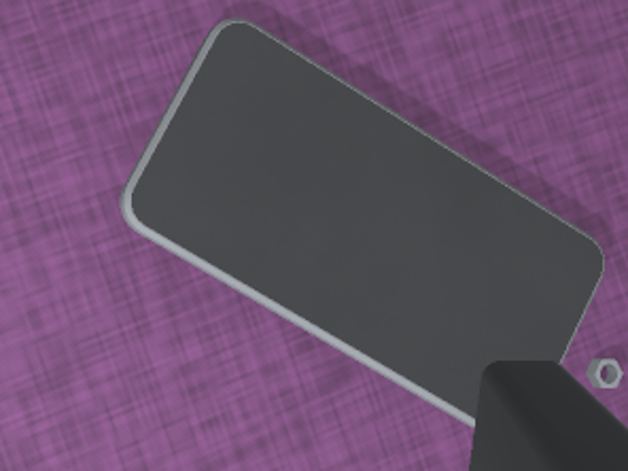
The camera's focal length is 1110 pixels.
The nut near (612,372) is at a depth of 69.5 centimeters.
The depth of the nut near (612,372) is 69.5 centimeters.
